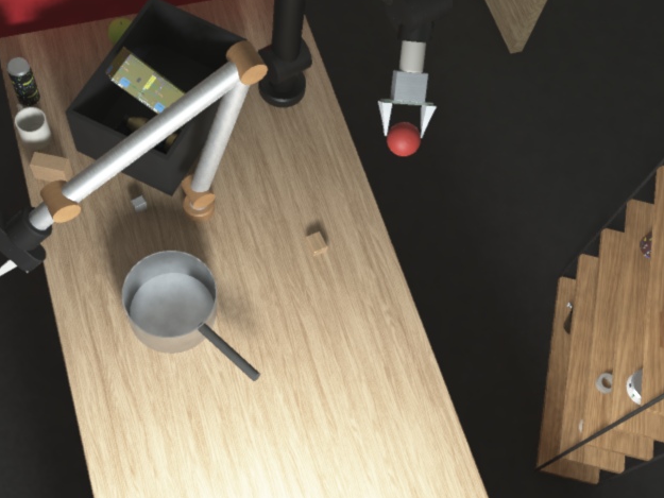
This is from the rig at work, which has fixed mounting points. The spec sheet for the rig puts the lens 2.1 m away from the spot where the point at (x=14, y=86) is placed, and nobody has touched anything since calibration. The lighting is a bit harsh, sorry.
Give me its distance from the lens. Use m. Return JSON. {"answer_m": 2.1}
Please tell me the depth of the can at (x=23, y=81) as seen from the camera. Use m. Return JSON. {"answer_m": 2.07}
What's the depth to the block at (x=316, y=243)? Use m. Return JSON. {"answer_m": 2.07}
